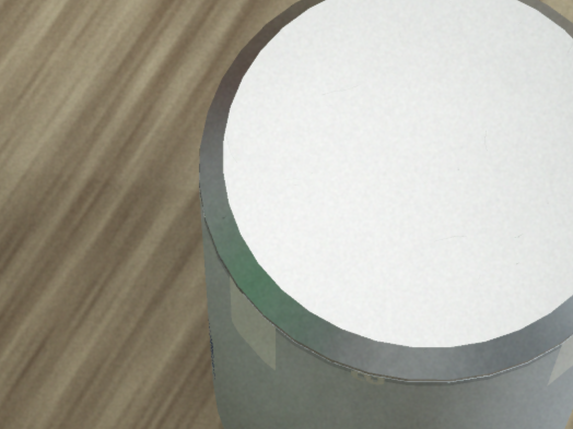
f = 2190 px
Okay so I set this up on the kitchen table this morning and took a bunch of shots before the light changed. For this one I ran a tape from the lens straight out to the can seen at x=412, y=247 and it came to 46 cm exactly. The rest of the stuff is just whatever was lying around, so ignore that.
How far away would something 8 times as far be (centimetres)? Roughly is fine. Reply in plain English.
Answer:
That would be 368 cm.
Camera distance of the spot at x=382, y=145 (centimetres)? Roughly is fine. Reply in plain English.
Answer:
47 cm from the camera.
